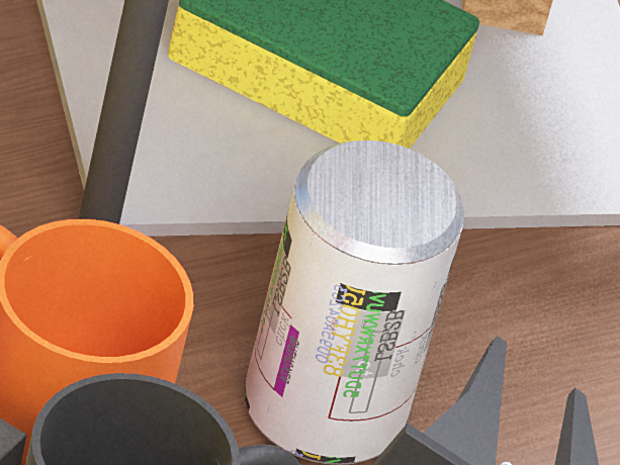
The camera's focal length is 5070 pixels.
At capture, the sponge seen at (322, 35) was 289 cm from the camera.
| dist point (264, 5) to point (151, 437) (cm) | 39 |
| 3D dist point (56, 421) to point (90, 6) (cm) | 45 |
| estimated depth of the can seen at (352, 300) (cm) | 264 |
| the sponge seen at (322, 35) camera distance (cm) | 289 |
